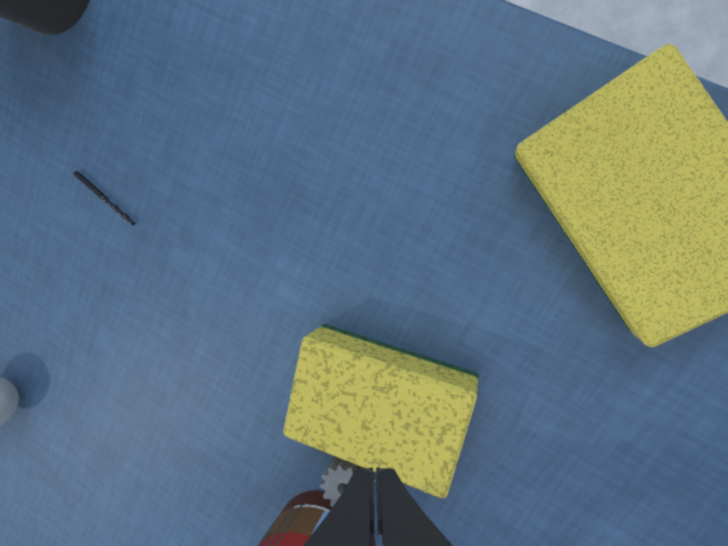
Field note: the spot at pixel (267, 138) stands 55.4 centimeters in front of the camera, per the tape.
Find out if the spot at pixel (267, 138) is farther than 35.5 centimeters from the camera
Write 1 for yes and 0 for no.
1
